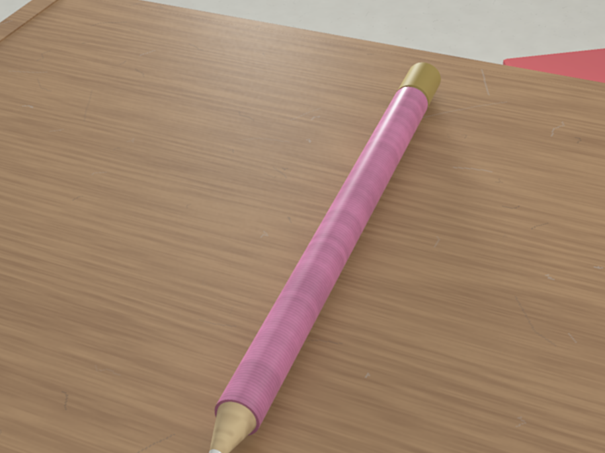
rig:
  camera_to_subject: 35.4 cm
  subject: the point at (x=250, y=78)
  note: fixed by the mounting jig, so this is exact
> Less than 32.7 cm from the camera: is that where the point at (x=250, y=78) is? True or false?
False.
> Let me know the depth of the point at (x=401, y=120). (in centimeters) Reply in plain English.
It's 31.4 cm away.
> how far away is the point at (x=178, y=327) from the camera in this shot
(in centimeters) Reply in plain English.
The depth is 26.4 cm.
